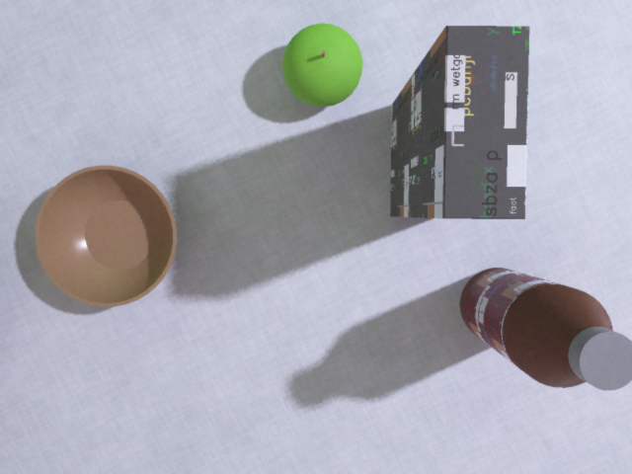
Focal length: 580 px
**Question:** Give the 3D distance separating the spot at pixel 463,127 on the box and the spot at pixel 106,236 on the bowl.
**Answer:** Around 31 centimeters

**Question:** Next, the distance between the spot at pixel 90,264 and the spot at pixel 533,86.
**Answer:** Around 38 centimeters

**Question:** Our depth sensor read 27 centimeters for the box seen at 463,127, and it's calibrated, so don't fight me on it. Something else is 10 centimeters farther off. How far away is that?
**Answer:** 37 centimeters

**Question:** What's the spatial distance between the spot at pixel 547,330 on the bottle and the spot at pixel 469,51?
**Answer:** Around 16 centimeters

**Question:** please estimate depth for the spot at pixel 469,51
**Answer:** Around 27 centimeters

